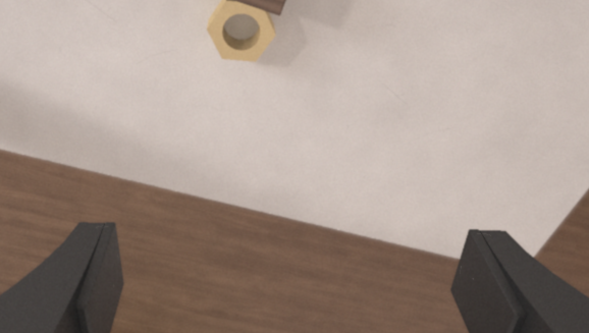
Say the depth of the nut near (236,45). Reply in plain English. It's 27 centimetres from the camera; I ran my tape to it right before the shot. In camera coordinates, the nut near (236,45) has a depth of 27 centimetres.
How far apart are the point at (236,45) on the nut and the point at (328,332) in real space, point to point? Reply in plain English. From the point at (236,45) on the nut to the point at (328,332) it is 109.3 centimetres.
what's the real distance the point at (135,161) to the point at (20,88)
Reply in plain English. A straight line from the point at (135,161) to the point at (20,88) would be 7.6 centimetres long.
